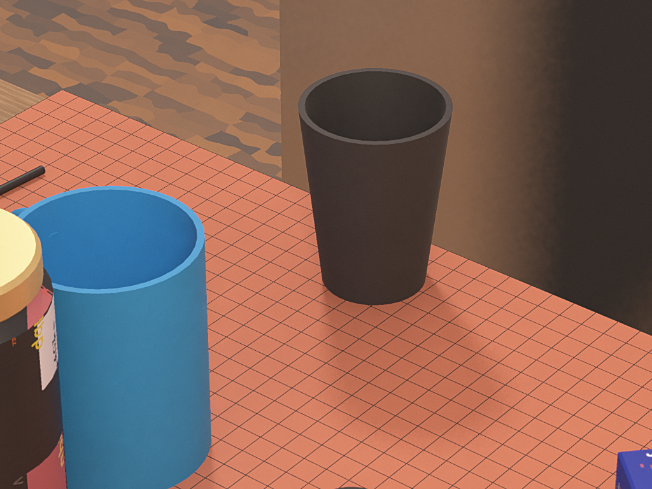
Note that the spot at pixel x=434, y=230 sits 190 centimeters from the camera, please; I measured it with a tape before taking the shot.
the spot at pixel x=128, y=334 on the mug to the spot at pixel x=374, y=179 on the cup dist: 18 centimeters
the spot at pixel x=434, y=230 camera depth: 190 centimeters
